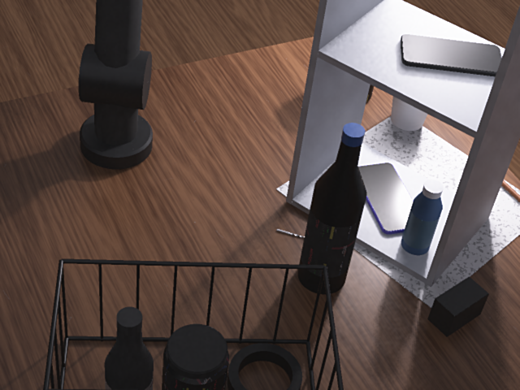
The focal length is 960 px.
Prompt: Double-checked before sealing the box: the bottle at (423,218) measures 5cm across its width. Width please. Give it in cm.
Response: 5cm.

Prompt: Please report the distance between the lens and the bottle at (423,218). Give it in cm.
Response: About 159cm.

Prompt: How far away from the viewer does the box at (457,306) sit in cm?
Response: About 153cm.

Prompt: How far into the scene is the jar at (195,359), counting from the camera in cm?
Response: About 130cm.

